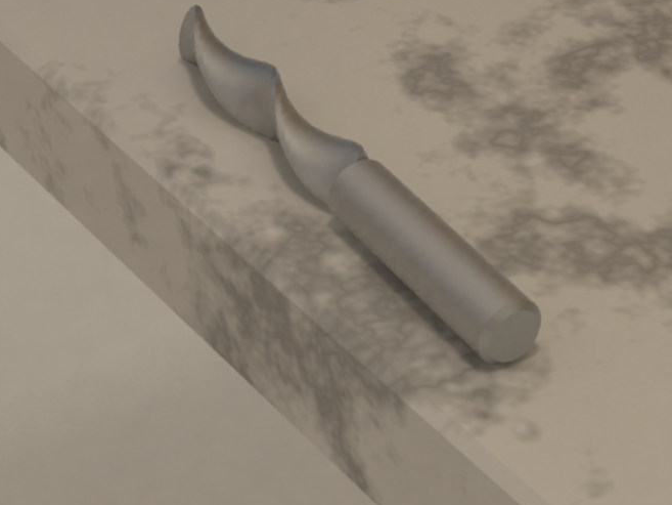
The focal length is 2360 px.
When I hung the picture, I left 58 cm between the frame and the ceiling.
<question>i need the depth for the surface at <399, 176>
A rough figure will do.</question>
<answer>The surface at <399, 176> sits about 39 cm away.</answer>
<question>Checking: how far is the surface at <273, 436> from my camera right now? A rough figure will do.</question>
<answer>Estimated at 138 cm.</answer>
